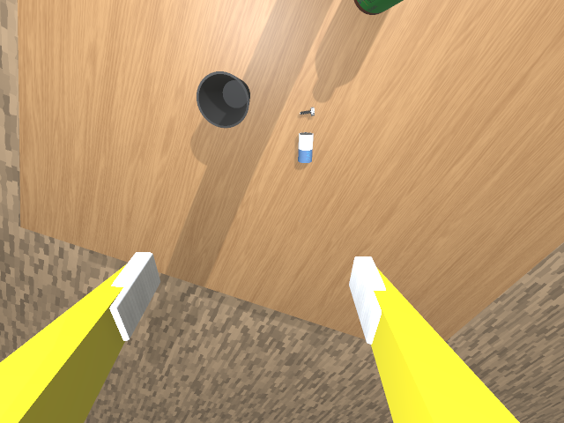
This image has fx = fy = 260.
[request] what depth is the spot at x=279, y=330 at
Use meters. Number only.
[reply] 1.873
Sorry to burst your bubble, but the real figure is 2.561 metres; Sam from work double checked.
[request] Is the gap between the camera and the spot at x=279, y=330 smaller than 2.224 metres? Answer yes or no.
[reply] No
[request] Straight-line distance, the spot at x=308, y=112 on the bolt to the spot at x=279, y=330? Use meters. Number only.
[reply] 2.397
